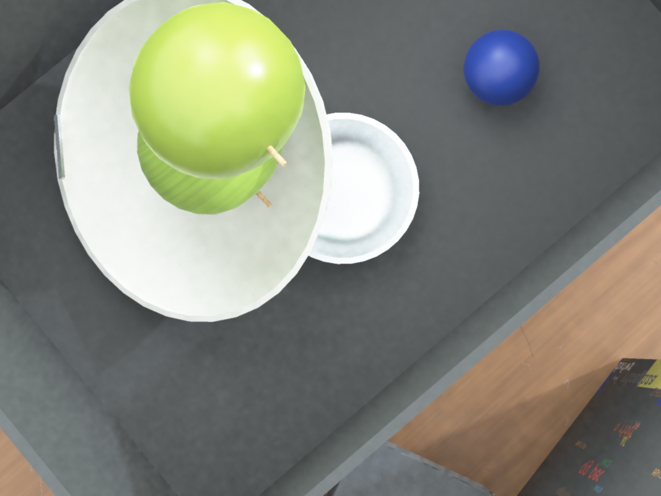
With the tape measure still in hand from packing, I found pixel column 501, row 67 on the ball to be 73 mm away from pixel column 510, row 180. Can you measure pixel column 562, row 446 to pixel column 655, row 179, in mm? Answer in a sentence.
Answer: The direct distance between pixel column 562, row 446 and pixel column 655, row 179 works out to 179 mm.
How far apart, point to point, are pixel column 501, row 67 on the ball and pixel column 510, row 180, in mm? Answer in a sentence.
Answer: The 3D distance between pixel column 501, row 67 on the ball and pixel column 510, row 180 comes to 73 mm.
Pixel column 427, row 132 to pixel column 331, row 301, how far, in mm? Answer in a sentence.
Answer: The direct distance between pixel column 427, row 132 and pixel column 331, row 301 works out to 117 mm.
